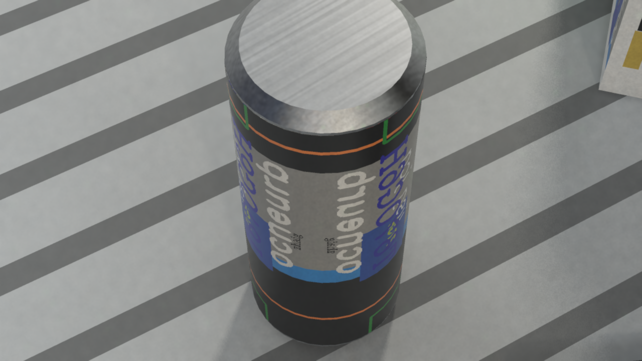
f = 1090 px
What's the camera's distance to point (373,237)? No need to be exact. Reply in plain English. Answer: Close to 32 cm.
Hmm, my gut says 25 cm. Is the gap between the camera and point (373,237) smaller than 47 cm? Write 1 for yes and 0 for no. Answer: 1
